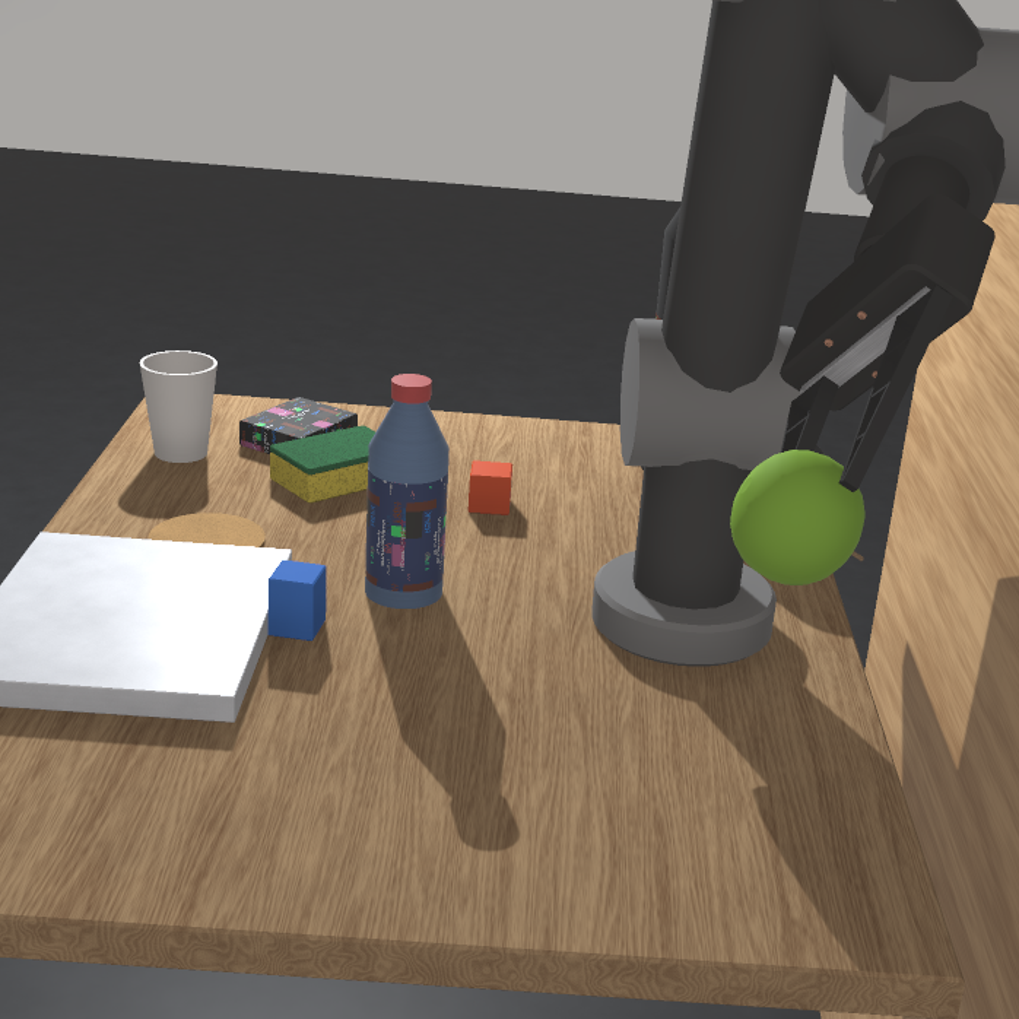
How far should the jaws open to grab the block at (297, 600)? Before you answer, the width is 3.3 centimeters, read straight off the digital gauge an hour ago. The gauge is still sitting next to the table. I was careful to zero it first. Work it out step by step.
Physical size ≈ 3.3 cm (your figure)
Answer: 3.3 cm
